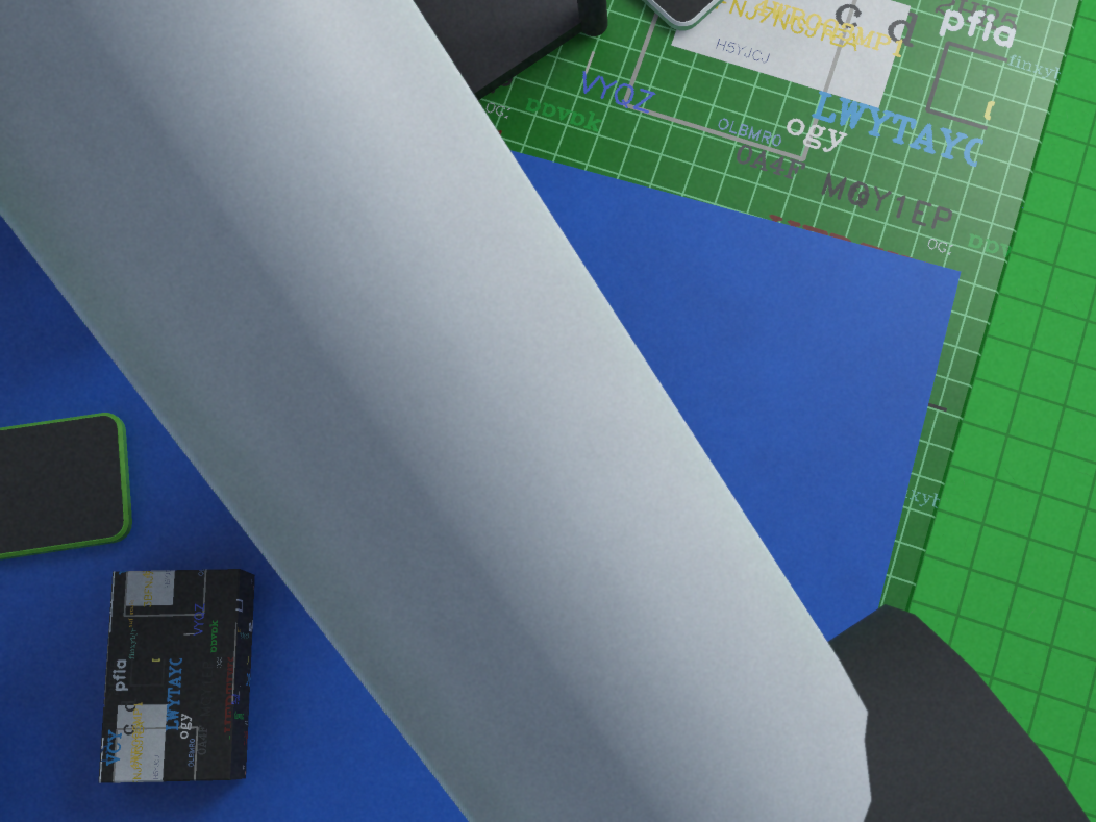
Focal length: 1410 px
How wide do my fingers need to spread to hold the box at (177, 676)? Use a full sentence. The true width of the box at (177, 676) is 68 millimeters.
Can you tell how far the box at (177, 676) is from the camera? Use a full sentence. The depth of the box at (177, 676) is 683 millimeters.
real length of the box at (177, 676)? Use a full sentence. The span of the box at (177, 676) along its longest direction is 100 millimeters.
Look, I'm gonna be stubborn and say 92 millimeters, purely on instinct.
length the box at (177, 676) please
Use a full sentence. The span of the box at (177, 676) along its longest direction is 100 millimeters.
